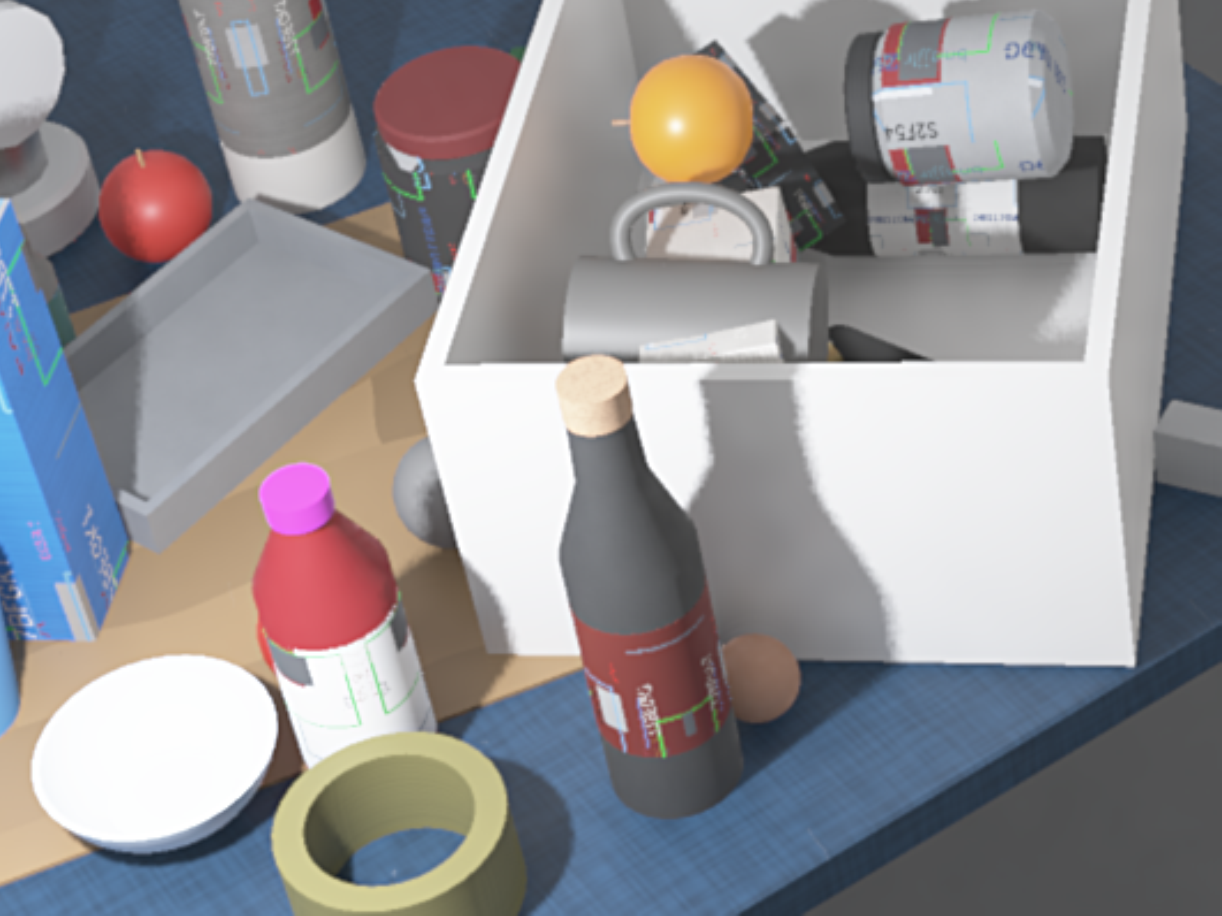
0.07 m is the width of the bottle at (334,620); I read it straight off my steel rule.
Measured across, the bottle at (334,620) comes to 0.07 m.
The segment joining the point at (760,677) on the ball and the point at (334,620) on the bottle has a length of 0.22 m.
